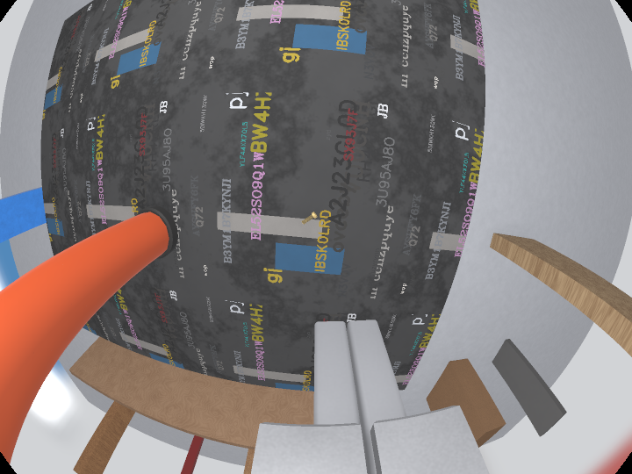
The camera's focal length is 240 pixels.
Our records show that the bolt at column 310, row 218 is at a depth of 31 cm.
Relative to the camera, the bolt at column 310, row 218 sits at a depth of 31 cm.
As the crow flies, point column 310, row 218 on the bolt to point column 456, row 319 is 151.4 cm.
